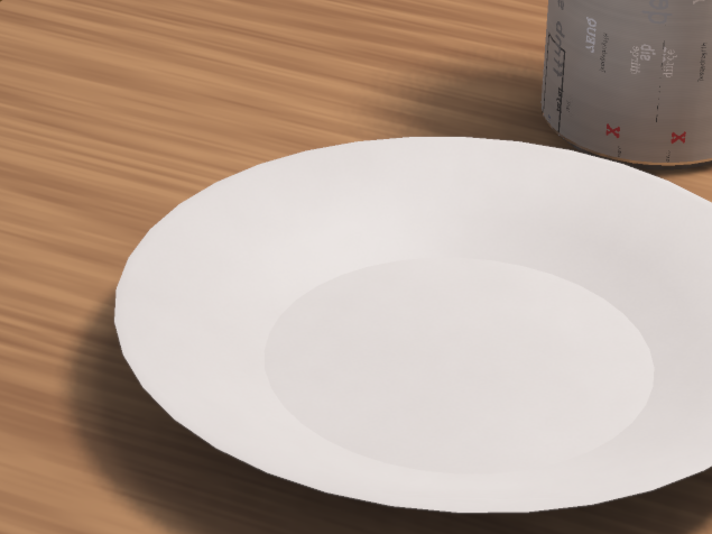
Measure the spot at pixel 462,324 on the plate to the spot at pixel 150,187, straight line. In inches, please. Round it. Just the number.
5
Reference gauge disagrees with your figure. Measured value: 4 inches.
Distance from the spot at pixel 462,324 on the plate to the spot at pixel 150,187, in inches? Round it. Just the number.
4
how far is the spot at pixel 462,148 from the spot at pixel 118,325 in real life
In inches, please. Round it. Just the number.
5
